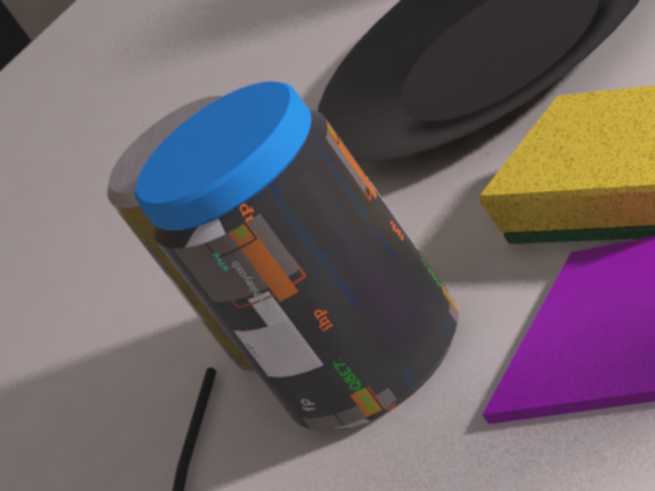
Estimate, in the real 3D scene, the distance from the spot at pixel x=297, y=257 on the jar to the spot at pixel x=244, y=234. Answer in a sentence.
The Euclidean distance from the spot at pixel x=297, y=257 on the jar to the spot at pixel x=244, y=234 measures 24 millimeters.
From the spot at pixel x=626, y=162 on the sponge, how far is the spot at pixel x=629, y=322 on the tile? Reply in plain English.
Straight-line distance, the spot at pixel x=626, y=162 on the sponge to the spot at pixel x=629, y=322 on the tile: 85 millimeters.
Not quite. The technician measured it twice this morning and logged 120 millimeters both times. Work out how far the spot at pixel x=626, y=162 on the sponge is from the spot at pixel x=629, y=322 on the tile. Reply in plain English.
Straight-line distance, the spot at pixel x=626, y=162 on the sponge to the spot at pixel x=629, y=322 on the tile: 120 millimeters.
